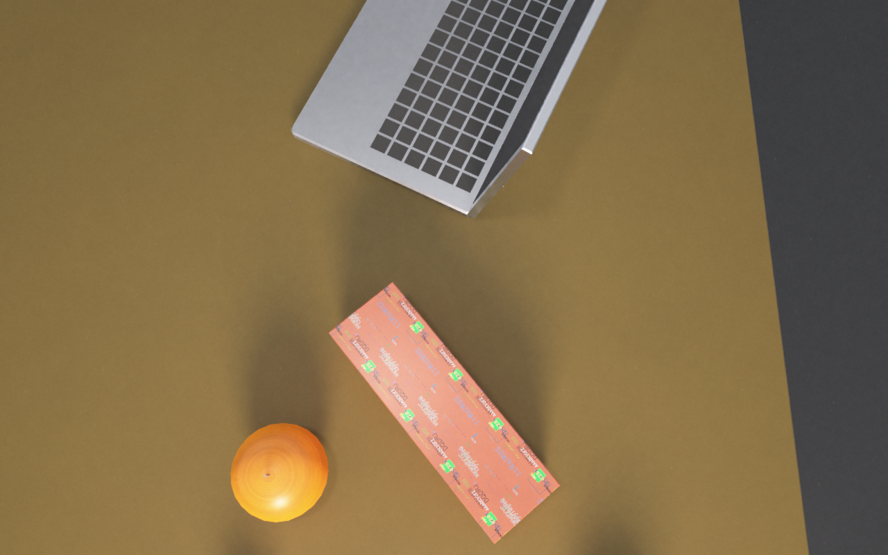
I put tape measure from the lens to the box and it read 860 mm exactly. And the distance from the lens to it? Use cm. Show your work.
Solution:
Depth = 86.0 cm (as stated)
There's nothing to calculate: the depth is 86.0 cm.
